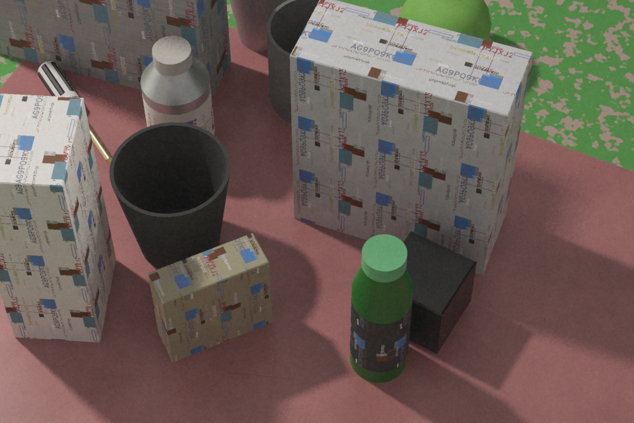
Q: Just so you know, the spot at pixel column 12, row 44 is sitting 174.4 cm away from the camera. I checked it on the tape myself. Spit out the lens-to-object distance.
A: 174.4 cm
